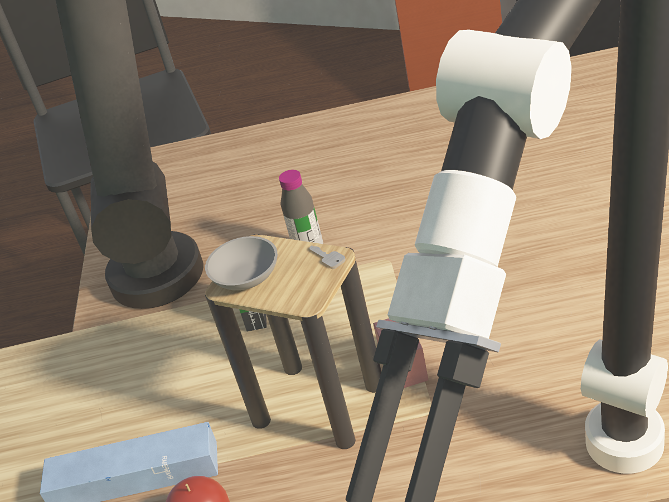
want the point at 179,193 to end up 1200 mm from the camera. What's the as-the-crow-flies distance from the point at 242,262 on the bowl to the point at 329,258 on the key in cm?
I get 9.9 centimeters.

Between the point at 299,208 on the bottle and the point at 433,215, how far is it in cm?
It's about 74 centimeters.

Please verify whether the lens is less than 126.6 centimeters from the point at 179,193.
no

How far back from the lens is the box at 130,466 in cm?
Roughly 114.1 centimeters.

